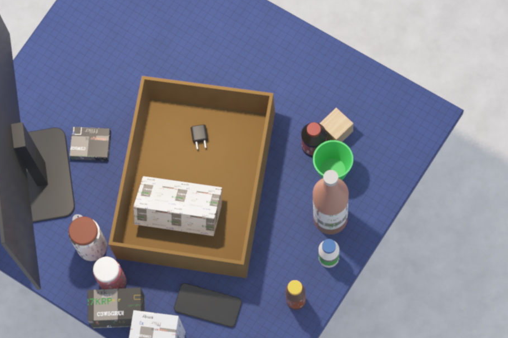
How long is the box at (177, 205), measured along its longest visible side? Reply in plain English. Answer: I make the box at (177, 205) about 0.19 m.
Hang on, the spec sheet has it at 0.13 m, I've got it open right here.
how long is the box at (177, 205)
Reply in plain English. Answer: 0.13 m, going by the figure you gave.
